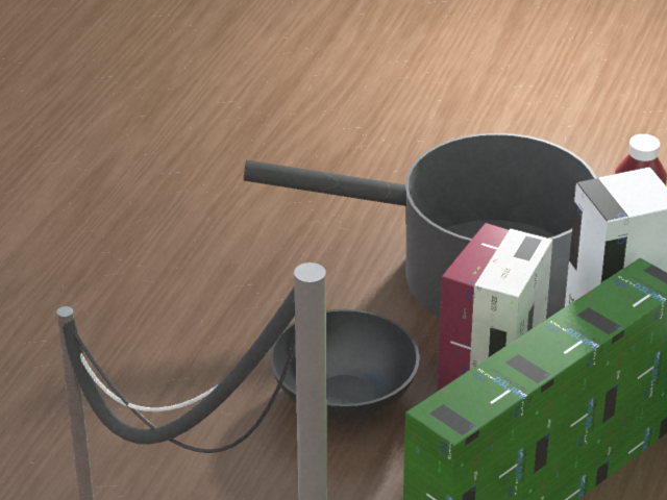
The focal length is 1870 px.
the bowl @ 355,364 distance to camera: 186 cm
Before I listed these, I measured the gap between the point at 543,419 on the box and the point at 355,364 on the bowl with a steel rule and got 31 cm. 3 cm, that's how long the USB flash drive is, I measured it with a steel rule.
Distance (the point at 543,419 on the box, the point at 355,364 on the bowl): 31 cm
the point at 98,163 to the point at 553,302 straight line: 59 cm
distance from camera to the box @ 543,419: 163 cm
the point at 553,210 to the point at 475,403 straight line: 52 cm
